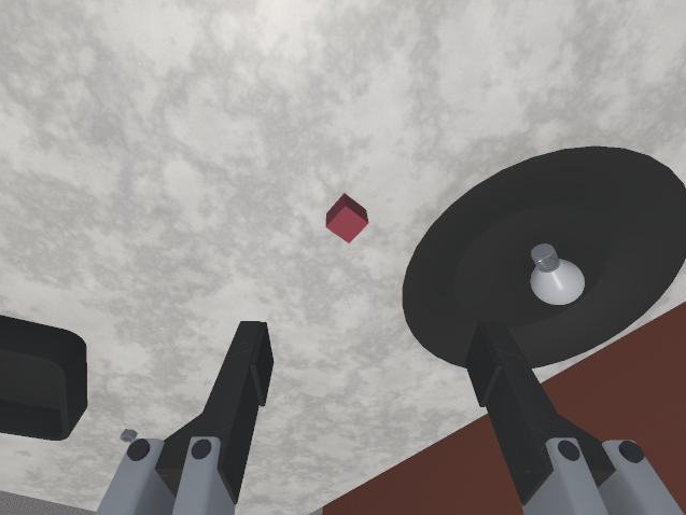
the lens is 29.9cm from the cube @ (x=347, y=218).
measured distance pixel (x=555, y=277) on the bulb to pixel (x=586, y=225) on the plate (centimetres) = 6.4
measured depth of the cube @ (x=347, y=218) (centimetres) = 29.9
